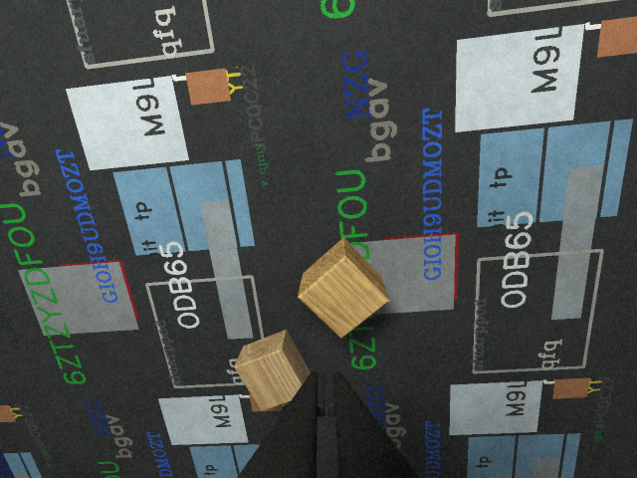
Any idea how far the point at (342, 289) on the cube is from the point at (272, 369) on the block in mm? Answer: 72 mm
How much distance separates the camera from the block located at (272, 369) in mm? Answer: 194 mm
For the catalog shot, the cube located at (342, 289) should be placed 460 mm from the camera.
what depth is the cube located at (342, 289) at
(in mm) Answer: 164 mm
